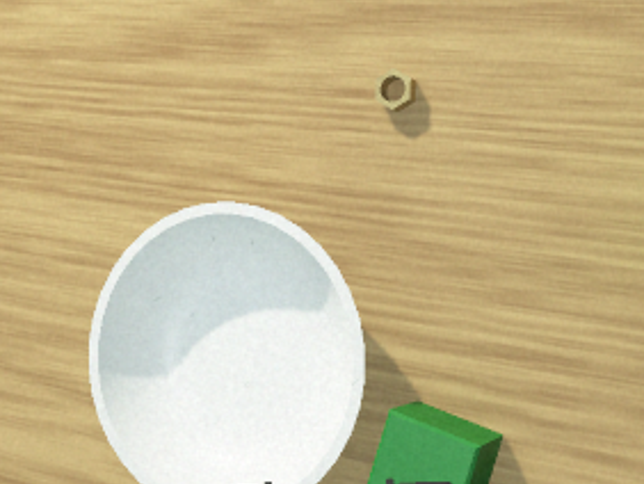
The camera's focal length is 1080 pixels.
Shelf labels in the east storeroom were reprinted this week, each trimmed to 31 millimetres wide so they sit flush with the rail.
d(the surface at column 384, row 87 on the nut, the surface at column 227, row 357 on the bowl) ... 85 millimetres
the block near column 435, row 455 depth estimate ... 255 millimetres
